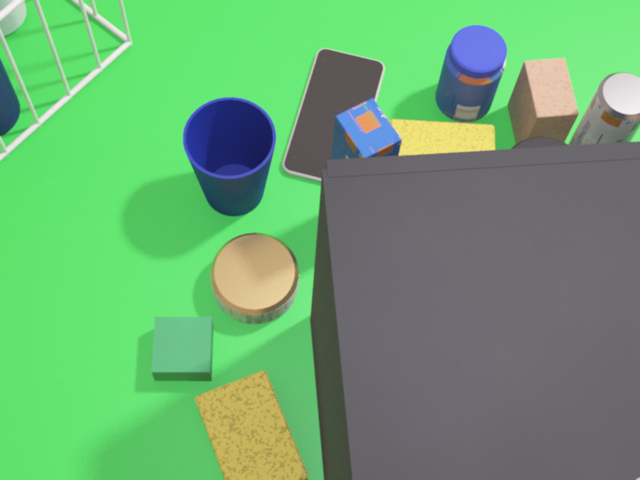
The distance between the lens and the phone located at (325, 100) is 43.1 in.
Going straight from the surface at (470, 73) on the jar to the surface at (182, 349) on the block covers 15.2 in.
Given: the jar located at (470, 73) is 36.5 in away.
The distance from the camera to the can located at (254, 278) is 35.4 in.
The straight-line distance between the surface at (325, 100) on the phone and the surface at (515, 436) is 19.4 in.
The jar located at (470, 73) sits 36.5 in from the camera.
